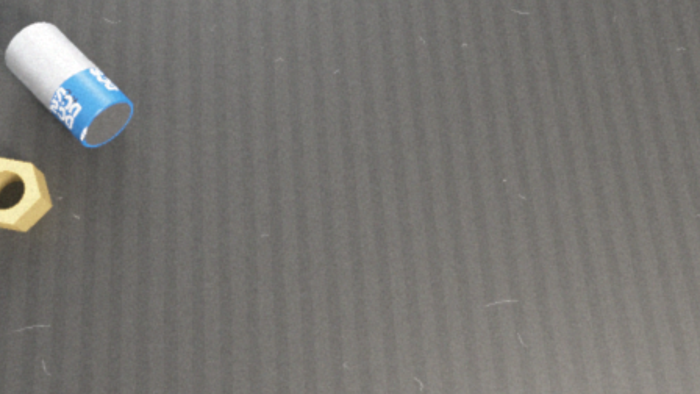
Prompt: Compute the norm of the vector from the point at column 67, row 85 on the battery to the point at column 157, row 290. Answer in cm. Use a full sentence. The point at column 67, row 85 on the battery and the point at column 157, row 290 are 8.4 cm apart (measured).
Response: In the real scene, the point at column 67, row 85 on the battery and the point at column 157, row 290 are separated by 8.4 cm, point to point.

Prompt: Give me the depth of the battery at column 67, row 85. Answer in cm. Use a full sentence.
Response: Seen from the camera, the battery at column 67, row 85 lies at a depth of 22.6 cm.

